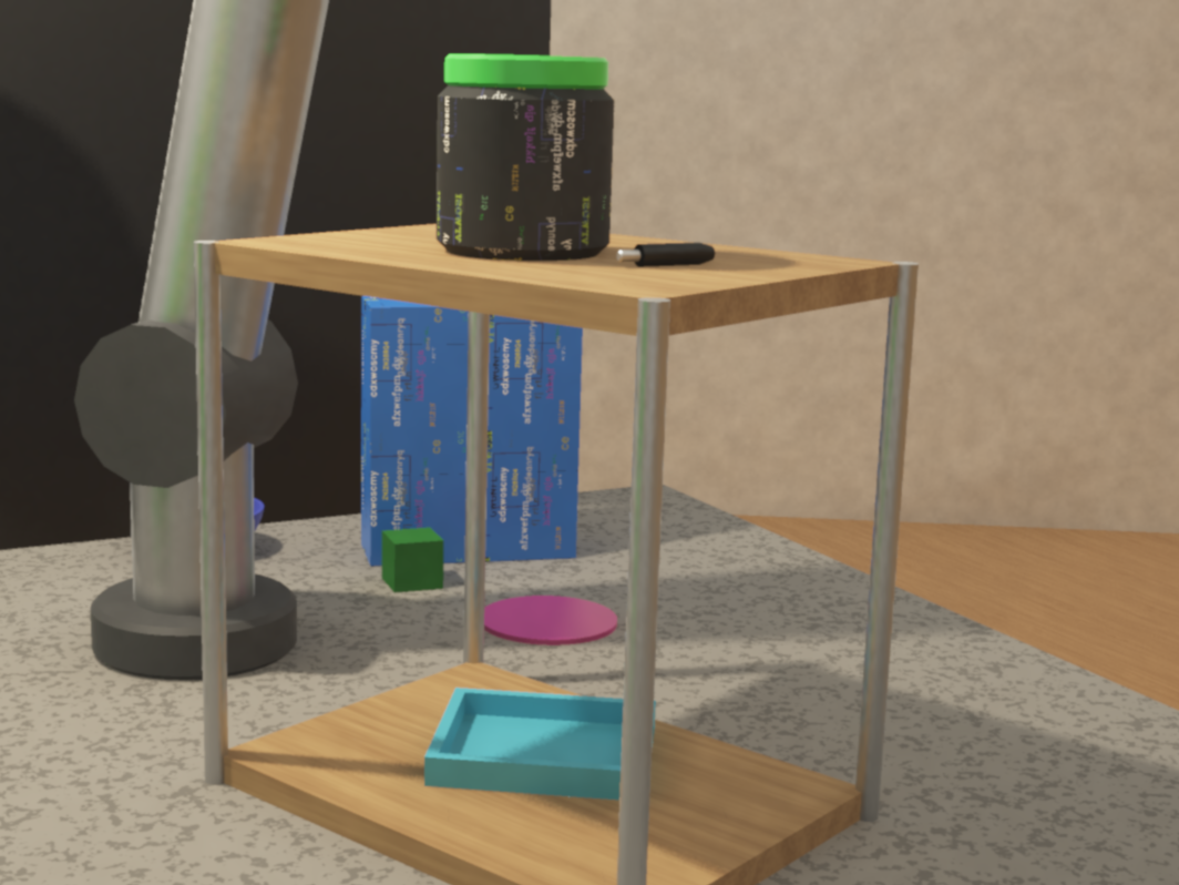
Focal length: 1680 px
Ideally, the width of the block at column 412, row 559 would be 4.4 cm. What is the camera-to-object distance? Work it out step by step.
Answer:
Real size ≈ 4.5 cm
Edges: (382, 560), (442, 560)
Size in pixels = 442 − 382 = 60 px
Distance from the camera = focal length × real size ÷ size in pixels = 1680 × 4.5 ÷ 60 = 126.0 cm
